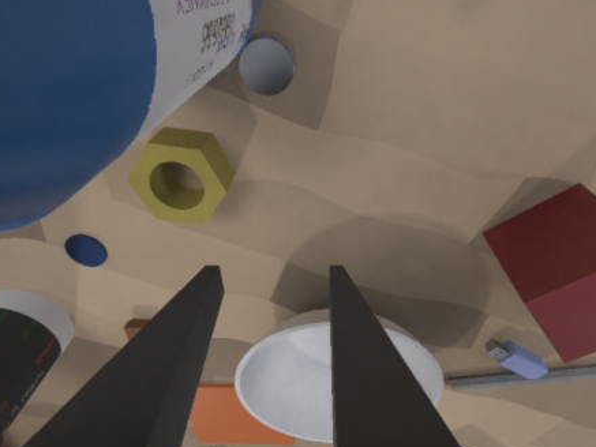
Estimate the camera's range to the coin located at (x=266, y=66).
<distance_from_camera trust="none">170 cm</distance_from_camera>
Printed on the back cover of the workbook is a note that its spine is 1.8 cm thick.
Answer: Around 15 cm.
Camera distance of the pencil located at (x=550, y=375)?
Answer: Around 24.5 cm.
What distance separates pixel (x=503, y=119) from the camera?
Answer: Around 15.7 cm.
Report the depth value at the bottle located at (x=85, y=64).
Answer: Around 4.3 cm.
